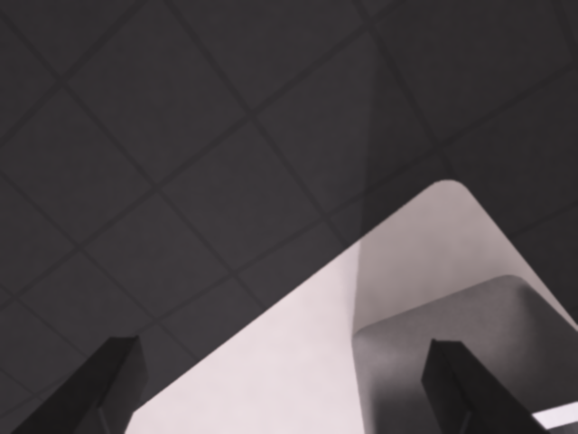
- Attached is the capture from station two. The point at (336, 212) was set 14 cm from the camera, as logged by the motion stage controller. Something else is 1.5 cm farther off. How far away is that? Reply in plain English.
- That comes to 15.5 cm.
